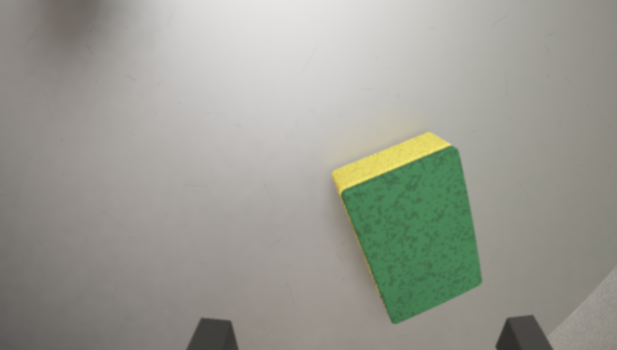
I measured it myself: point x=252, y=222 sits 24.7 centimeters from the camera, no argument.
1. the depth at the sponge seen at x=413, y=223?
21.5 centimeters
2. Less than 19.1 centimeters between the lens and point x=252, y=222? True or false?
False
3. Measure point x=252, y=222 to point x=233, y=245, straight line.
2.3 centimeters
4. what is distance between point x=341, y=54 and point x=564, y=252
29.1 centimeters
